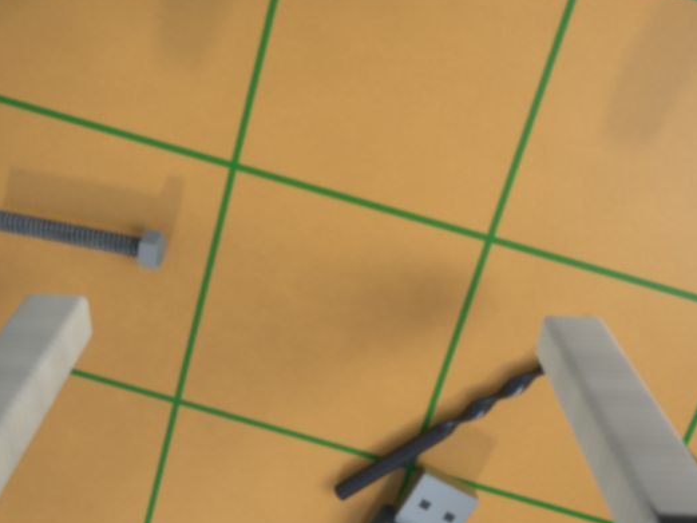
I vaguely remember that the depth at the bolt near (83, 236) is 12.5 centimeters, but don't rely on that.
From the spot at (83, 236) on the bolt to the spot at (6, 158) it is 2.1 centimeters.
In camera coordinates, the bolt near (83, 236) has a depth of 12 centimeters.
